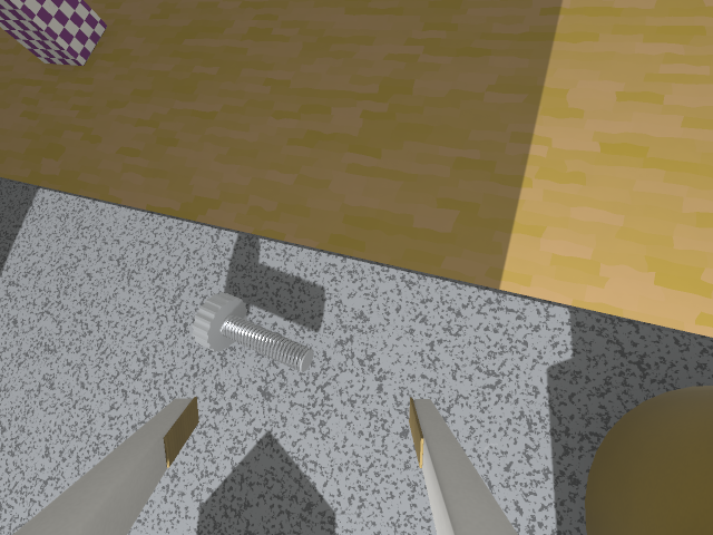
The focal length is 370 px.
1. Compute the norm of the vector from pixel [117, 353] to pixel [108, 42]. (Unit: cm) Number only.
161.1
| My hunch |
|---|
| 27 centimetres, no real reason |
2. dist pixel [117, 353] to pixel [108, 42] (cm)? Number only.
161.1
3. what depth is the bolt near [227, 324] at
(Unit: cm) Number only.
15.3
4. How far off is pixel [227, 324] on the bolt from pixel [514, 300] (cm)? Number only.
11.5
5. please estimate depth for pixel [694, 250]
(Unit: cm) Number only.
67.5
